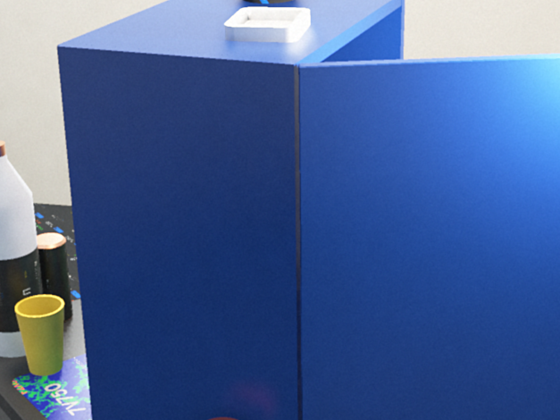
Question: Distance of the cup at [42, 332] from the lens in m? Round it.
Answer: About 1.46 metres

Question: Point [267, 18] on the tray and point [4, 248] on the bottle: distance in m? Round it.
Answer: About 0.57 metres

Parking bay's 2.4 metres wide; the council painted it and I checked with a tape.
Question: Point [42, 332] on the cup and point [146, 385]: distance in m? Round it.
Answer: About 0.35 metres

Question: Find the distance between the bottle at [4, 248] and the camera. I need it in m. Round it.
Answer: About 1.48 metres

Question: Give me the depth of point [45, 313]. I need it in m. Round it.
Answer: About 1.51 metres

